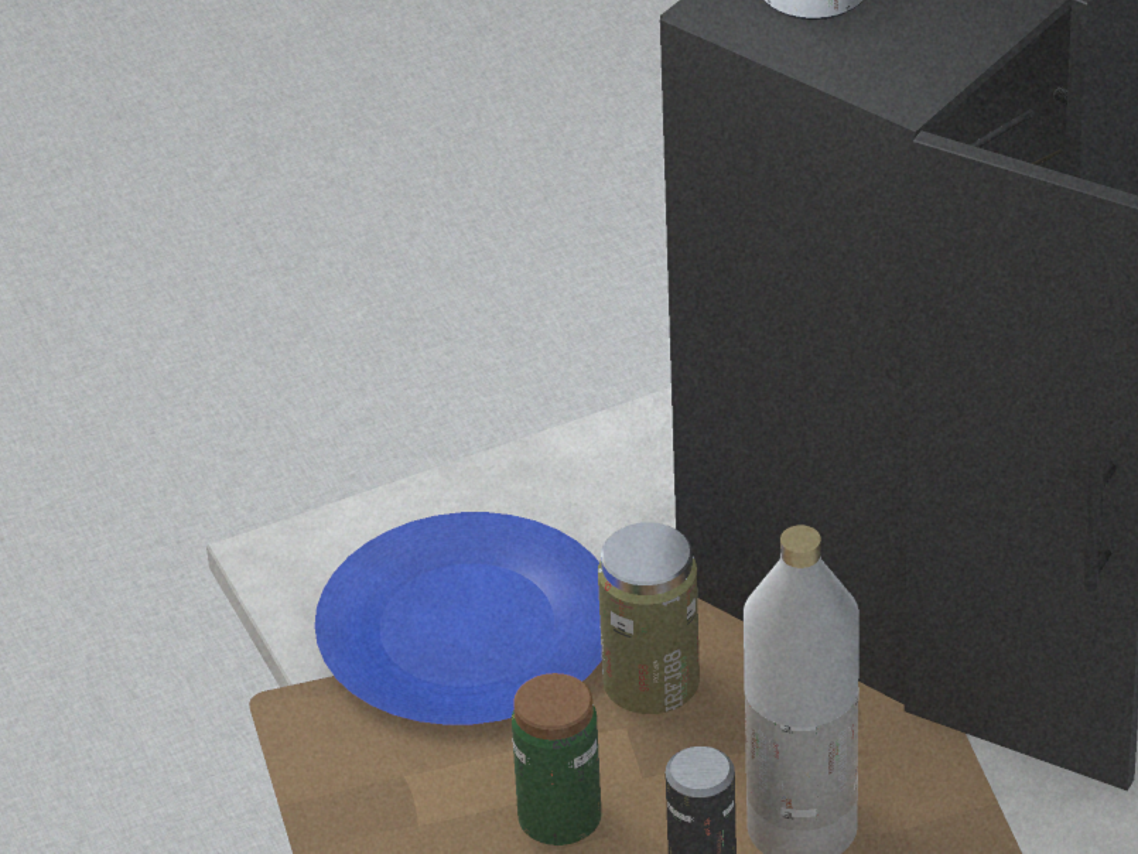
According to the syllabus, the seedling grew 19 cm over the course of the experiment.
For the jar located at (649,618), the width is 8 cm.
